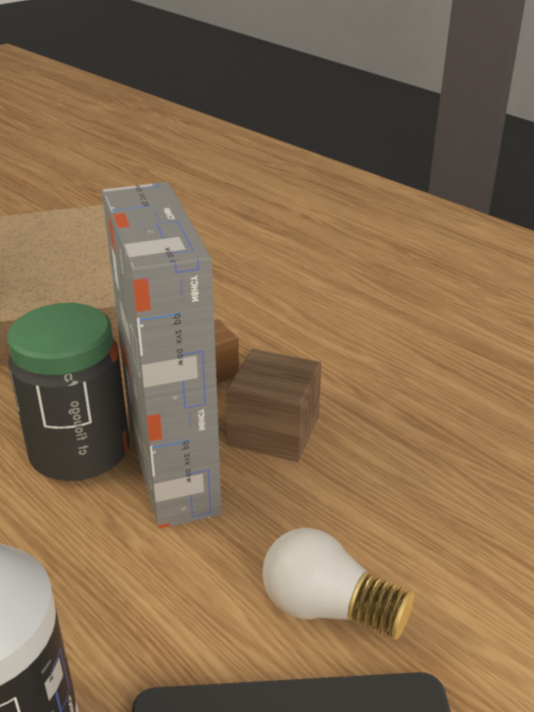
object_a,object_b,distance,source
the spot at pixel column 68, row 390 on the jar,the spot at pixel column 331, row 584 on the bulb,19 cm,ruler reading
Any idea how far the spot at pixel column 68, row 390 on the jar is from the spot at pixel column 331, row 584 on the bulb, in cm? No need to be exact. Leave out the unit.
19

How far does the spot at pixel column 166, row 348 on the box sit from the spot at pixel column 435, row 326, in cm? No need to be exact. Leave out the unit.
33

